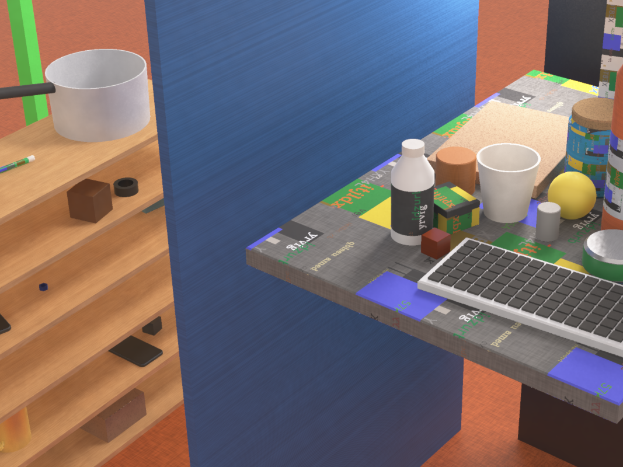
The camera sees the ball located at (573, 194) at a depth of 1.74 m.
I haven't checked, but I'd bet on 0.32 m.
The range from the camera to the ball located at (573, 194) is 1.74 m.
